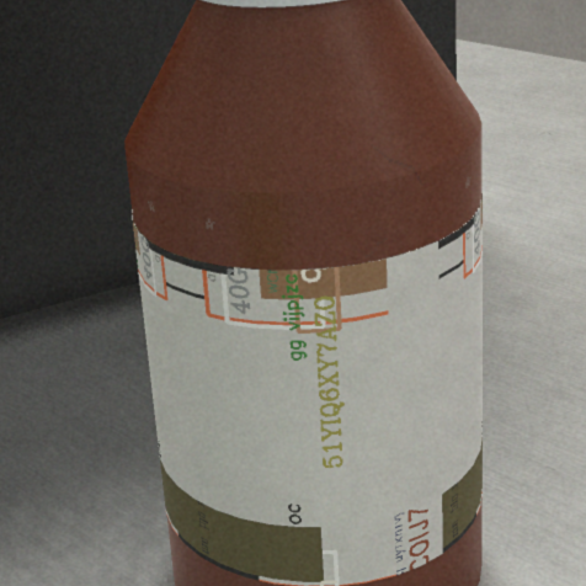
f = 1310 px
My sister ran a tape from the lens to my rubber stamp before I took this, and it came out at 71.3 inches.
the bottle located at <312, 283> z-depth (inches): 7.1
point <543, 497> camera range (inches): 9.8
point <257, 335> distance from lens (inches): 7.3
